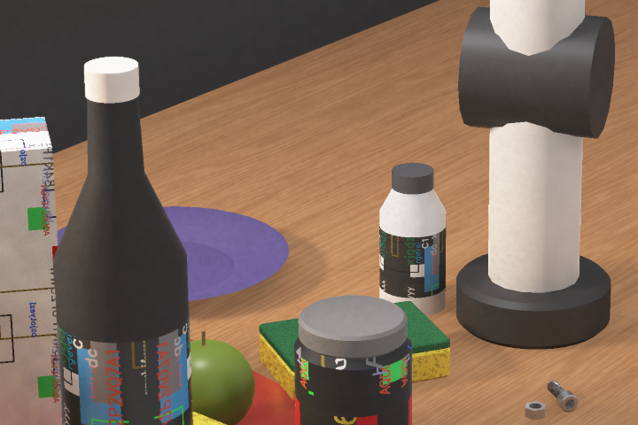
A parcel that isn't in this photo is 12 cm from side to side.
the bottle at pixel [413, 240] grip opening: 5 cm.
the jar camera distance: 149 cm.
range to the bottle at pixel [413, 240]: 176 cm.
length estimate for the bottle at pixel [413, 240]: 10 cm.
